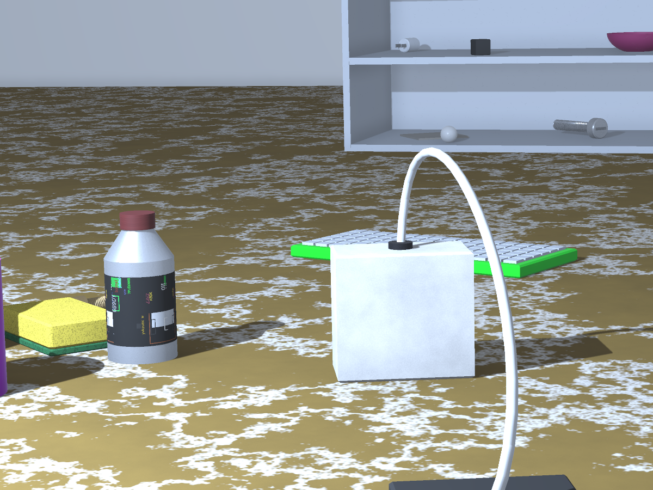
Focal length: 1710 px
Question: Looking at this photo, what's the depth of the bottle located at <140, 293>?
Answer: 143.2 centimeters.

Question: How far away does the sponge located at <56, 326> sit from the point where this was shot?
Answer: 147.7 centimeters.

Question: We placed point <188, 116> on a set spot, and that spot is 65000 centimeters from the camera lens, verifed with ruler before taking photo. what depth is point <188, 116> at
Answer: I think there's been a mix-up: it looks like 406.4 centimeters, not 65000 centimeters.

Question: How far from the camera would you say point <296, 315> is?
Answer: 163.5 centimeters.

